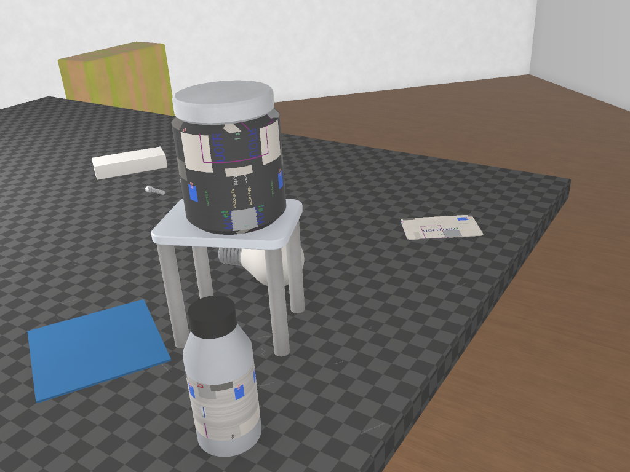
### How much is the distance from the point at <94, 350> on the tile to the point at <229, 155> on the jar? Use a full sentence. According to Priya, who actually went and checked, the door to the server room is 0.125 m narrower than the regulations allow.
Between the point at <94, 350> on the tile and the point at <229, 155> on the jar, the distance is 0.222 m.

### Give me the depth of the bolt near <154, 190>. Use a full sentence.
The distance from the camera to the bolt near <154, 190> is 0.842 m.

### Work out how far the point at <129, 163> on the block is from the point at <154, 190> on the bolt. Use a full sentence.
Measured point to point, the point at <129, 163> on the block and the point at <154, 190> on the bolt are 0.1 m apart.

